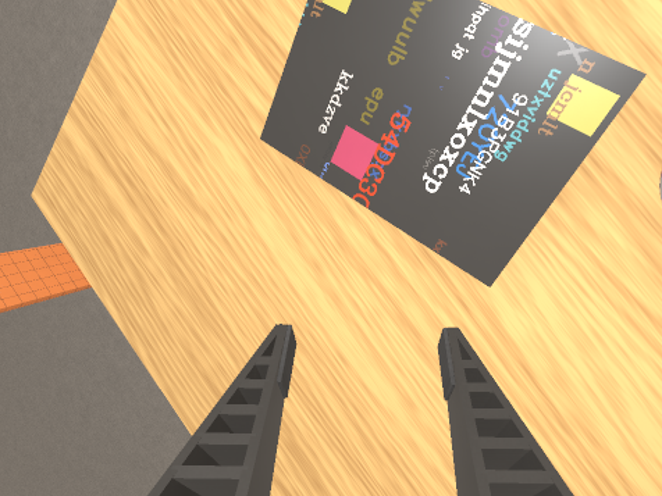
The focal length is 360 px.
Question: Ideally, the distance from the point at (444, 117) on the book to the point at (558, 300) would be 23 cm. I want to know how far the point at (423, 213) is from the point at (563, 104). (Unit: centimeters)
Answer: Approximately 10.7 cm.

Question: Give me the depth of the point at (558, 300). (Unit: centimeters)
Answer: Approximately 24.5 cm.

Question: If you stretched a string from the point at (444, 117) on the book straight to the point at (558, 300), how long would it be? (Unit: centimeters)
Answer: Approximately 15.6 cm.

